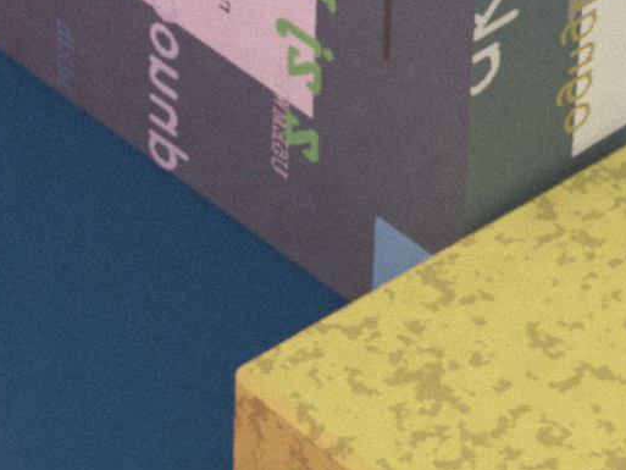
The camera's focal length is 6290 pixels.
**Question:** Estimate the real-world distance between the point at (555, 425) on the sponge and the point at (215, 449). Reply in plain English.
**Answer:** Somewhere around 2.7 inches.

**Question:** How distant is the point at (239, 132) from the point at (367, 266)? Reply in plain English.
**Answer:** That's roughly 1.3 inches.

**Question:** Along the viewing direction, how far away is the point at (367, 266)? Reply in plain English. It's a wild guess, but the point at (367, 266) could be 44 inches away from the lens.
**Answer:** It's 40.2 inches away.

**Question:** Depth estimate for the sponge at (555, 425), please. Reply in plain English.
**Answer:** Approximately 37.8 inches.

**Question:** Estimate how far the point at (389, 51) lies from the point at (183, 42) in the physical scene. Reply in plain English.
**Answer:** Around 2.2 inches, point to point.

